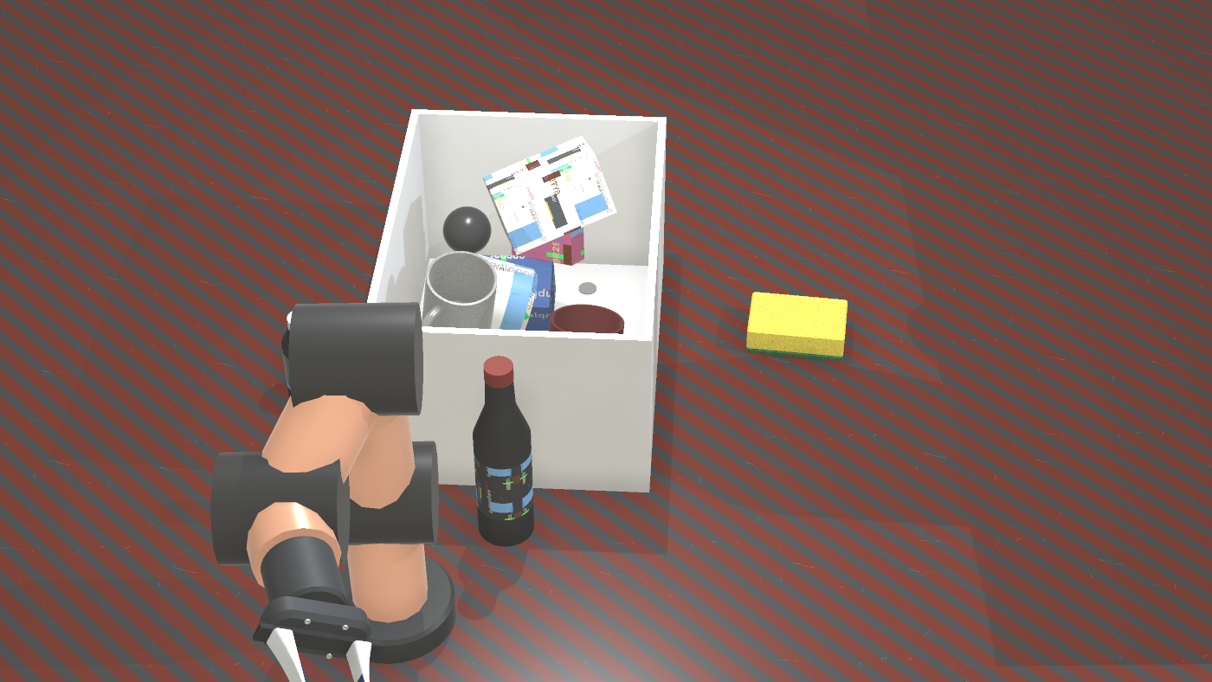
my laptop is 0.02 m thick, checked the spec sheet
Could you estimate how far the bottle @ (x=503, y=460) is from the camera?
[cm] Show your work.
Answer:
True size ≈ 5.9 cm
Endpoints: (474, 452), (531, 449)
Size in pixels = √((531 - 474)² + (452 - 449)²) = 57 px
Focal length ≈ 2020 px
Distance = focal length × true size / size in pixels = 2020 × 5.9 / 57 = 209.1 cm
